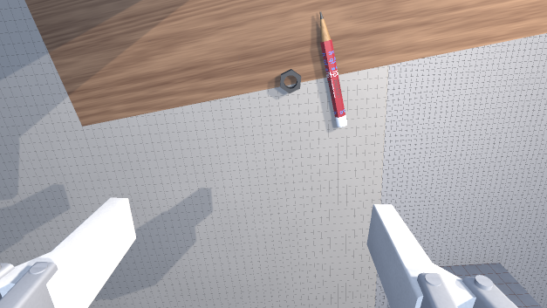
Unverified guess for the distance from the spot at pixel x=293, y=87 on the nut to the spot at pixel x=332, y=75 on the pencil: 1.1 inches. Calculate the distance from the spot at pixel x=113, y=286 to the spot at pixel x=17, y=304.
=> roughly 14.8 inches
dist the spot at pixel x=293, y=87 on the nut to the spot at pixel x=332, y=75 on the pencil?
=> roughly 1.5 inches
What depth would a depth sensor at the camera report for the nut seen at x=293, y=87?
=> roughly 11.6 inches
